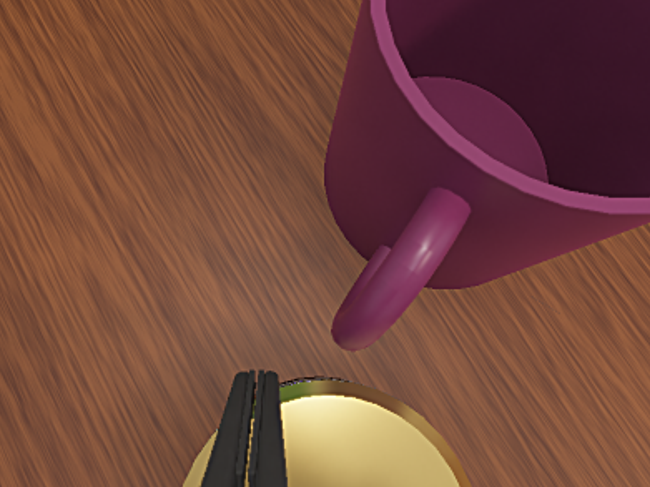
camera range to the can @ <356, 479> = 5.2 in
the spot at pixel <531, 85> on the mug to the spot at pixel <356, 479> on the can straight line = 5.9 in
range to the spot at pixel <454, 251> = 5.2 in
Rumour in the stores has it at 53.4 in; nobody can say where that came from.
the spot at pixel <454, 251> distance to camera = 5.2 in
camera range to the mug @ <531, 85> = 7.2 in
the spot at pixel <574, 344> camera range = 7.2 in
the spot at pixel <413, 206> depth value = 4.7 in
